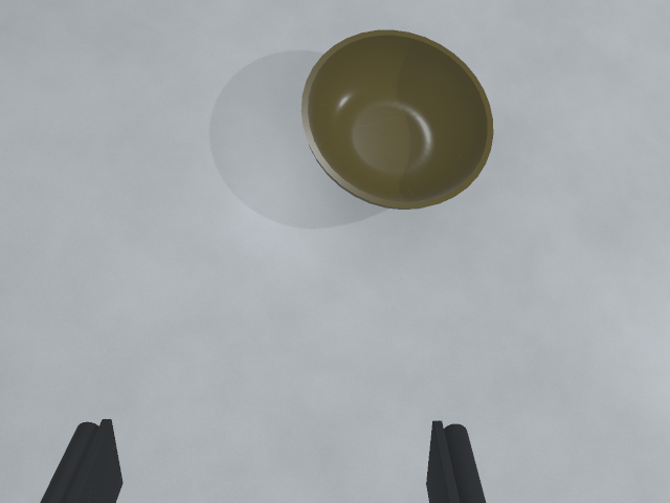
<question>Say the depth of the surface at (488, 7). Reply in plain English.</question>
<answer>The z-distance from the camera to the surface at (488, 7) is 0.376 m.</answer>
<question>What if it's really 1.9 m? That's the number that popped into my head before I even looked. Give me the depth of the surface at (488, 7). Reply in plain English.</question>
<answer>Along the camera's viewing axis, the surface at (488, 7) is 0.376 m out.</answer>
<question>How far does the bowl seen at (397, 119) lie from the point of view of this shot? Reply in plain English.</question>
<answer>The bowl seen at (397, 119) is at a depth of 0.341 m.</answer>
